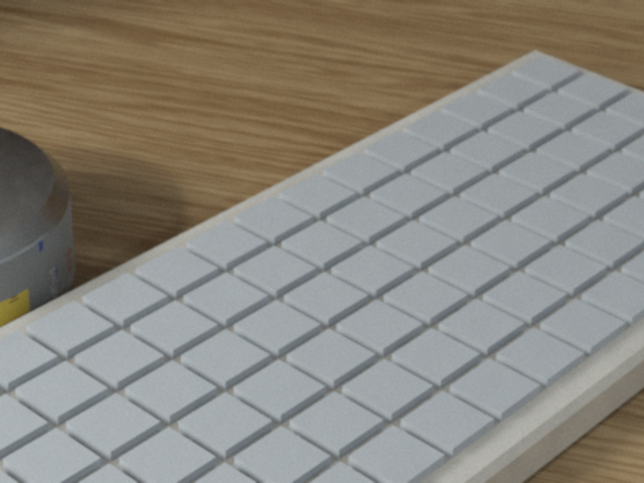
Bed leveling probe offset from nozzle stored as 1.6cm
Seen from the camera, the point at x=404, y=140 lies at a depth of 52.7cm.
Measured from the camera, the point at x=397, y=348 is 43.9cm away.
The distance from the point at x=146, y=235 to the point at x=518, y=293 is 11.9cm.
